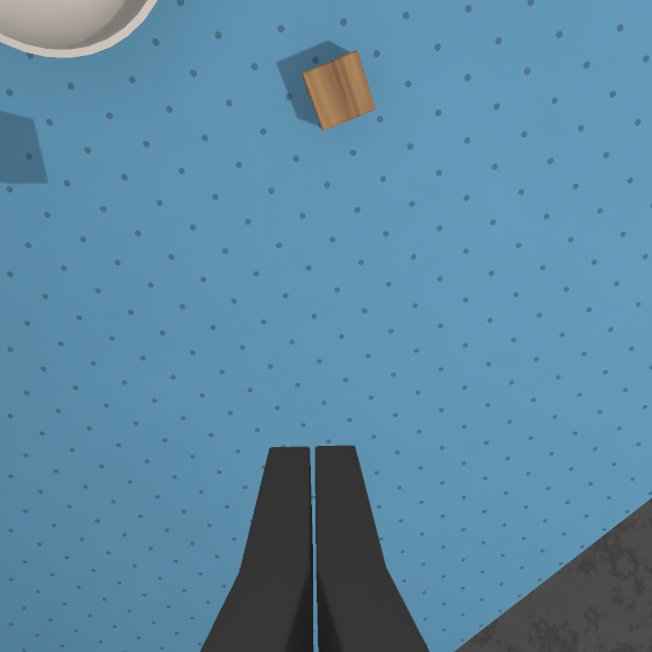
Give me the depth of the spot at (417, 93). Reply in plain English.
It's about 0.266 m away.
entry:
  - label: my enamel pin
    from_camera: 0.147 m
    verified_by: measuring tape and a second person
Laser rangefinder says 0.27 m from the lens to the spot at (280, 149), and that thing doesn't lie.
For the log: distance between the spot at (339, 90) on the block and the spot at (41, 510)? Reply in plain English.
It comes to 0.318 m.
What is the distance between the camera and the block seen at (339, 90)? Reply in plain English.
0.237 m.
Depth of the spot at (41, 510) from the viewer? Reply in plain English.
Depth: 0.354 m.
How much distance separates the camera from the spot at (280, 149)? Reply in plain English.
I'll go with the given 0.27 m.
